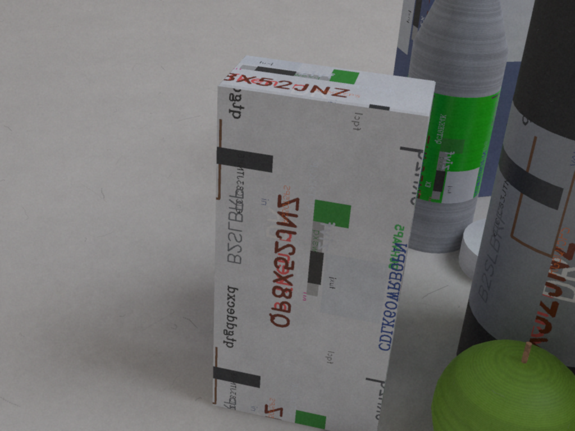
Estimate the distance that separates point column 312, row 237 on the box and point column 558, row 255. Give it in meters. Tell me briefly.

About 0.11 meters, straight-line.

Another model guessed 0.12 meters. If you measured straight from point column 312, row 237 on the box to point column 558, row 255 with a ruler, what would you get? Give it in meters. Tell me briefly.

They're about 0.11 meters apart.

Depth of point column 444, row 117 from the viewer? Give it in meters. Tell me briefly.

Depth: 0.48 meters.

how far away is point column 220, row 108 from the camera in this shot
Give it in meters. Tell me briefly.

Somewhere near 0.31 meters.

